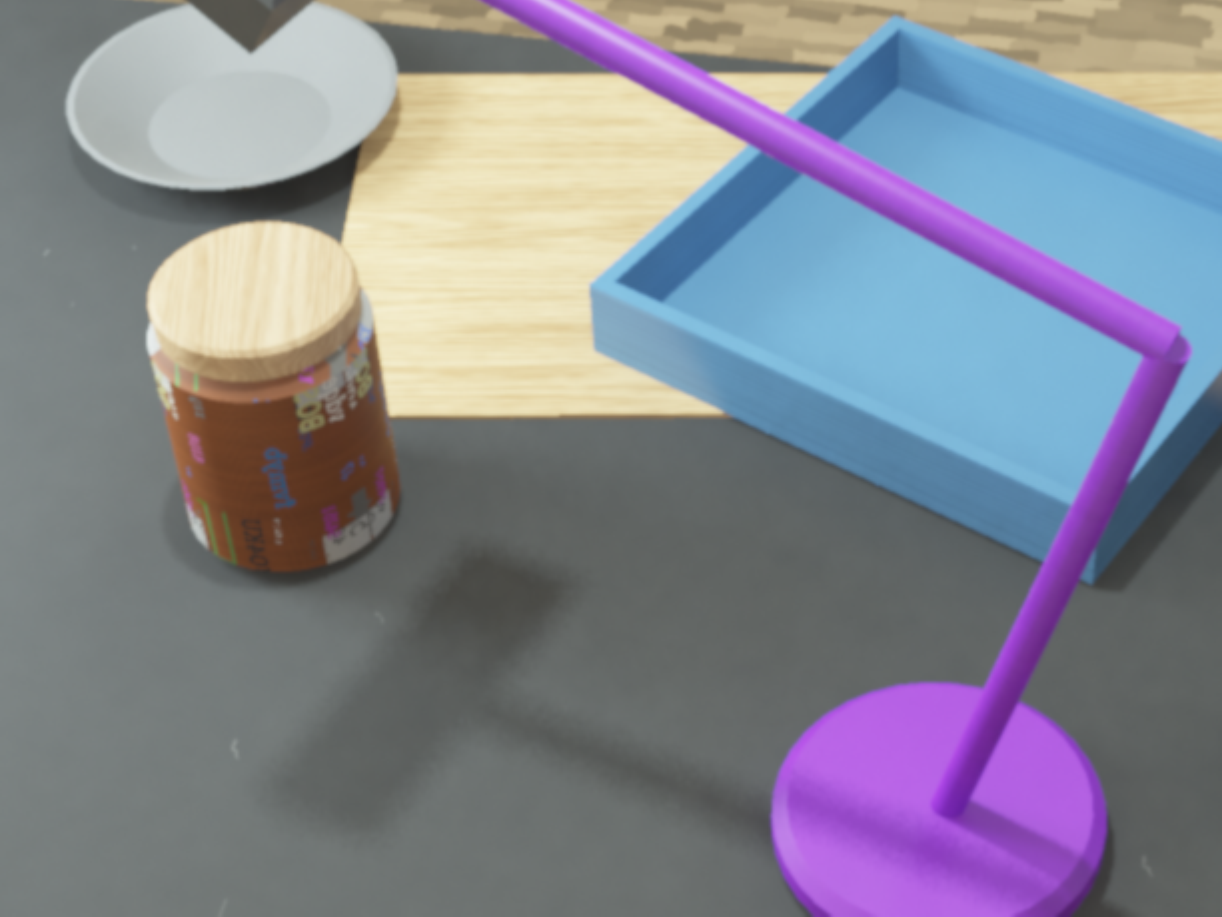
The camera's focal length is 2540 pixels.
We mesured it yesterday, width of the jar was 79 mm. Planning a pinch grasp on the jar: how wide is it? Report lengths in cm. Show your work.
True size: about 7.9 cm (your figure)
There's nothing to calculate: the width is 7.9 cm.
